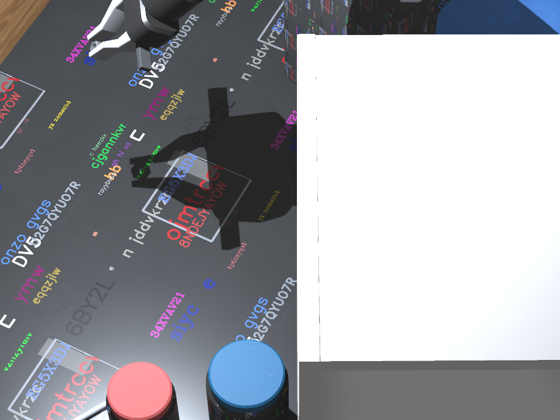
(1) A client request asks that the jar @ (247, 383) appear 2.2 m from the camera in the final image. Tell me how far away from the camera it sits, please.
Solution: approximately 1.62 m
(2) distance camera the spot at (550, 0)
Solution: approximately 2.01 m
